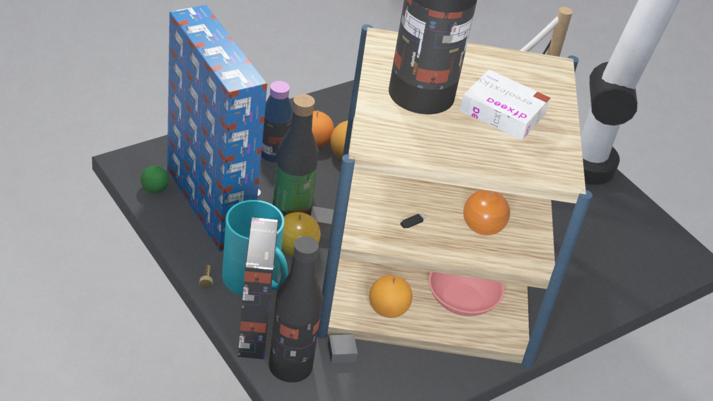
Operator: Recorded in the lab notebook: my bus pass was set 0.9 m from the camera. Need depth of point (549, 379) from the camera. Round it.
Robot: 2.4 m
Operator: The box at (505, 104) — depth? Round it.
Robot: 1.5 m
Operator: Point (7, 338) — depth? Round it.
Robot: 2.3 m
